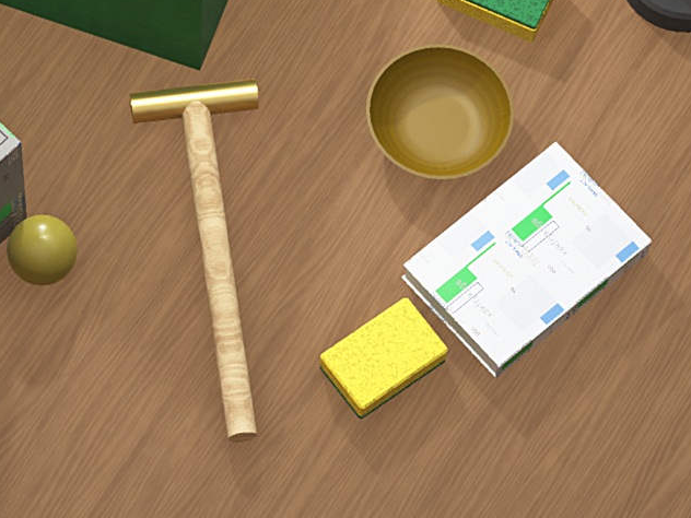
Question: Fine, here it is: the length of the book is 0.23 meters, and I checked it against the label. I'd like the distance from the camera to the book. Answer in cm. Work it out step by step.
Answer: Actual span ≈ 23.0 cm (from the question)
Edge pixels: (446, 324), (605, 193)
Span in the image = √((605 − 446)² + (324 − 193)²) = 206 px
Focal length ≈ 3930 px
Depth = focal length × actual span ÷ span in the image = 3930 × 23.0 ÷ 206 = 438.8 cm
